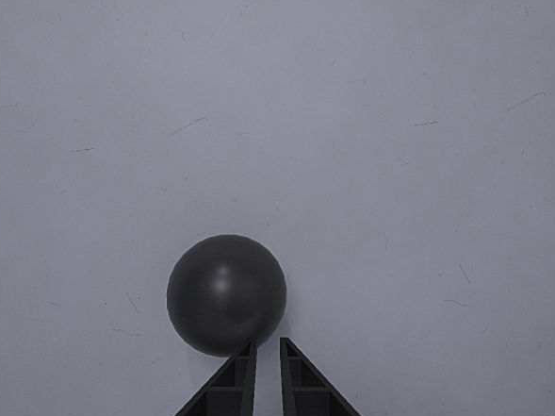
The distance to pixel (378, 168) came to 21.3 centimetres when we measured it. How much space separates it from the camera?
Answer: 21.3 centimetres
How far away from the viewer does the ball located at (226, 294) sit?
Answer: roughly 15.3 centimetres
